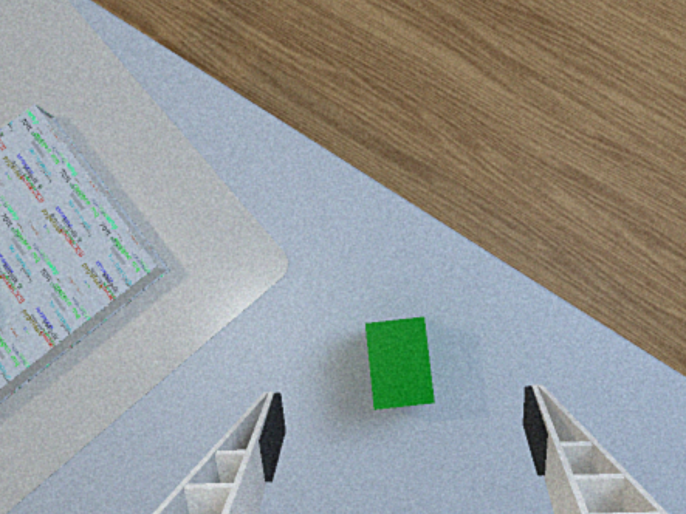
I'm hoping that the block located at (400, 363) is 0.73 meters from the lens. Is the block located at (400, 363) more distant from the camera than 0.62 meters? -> no
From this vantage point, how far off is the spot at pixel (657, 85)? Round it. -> roughly 1.27 meters
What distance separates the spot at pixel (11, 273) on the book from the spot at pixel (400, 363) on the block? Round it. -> roughly 0.29 meters
